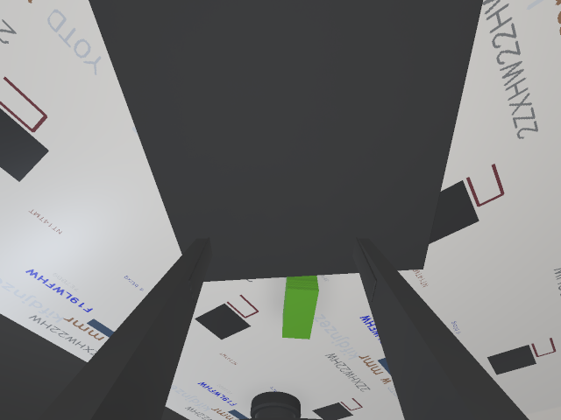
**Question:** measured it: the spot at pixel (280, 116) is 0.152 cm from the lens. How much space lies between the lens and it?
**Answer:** I think there's been a mix-up: it looks like 0.152 m, not 0.152 cm.

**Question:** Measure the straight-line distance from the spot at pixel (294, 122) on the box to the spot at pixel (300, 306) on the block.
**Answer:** 0.212 m

